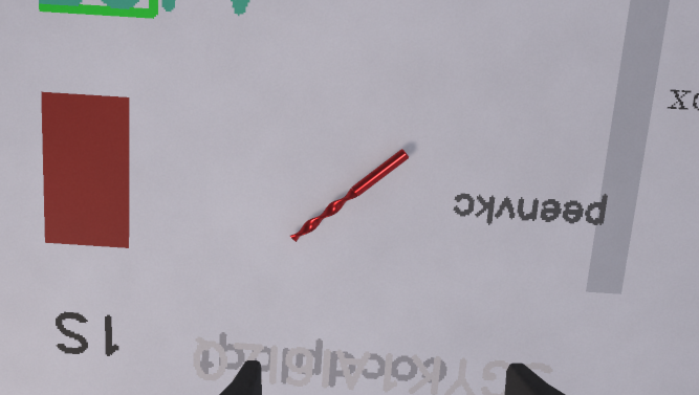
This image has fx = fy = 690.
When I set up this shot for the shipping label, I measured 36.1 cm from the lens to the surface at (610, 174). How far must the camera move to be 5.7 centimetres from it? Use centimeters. 30.4 centimetres.
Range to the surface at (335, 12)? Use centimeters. 34 centimetres.
